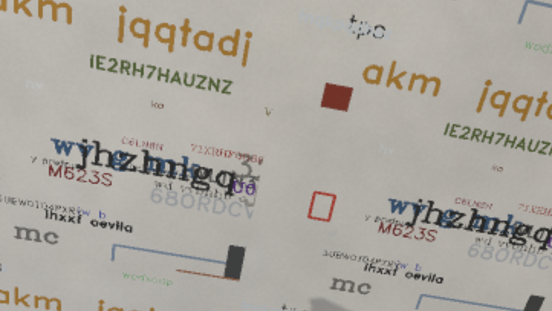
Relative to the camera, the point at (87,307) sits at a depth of 20cm.
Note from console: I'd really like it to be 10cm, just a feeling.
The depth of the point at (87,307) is 20cm.
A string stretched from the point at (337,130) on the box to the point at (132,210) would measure 6cm.
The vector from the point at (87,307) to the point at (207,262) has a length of 4cm.
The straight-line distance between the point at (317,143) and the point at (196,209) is 4cm.
